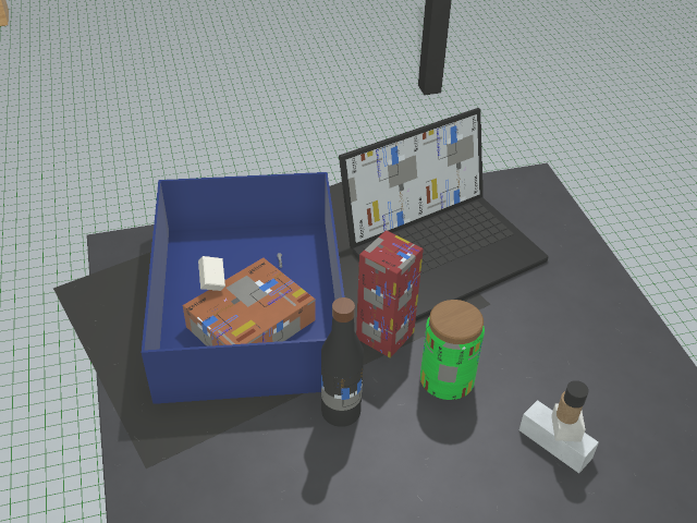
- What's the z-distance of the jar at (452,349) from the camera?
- 1.2 m
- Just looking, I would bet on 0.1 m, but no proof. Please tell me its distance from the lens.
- 1.2 m
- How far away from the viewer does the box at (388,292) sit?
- 1.26 m
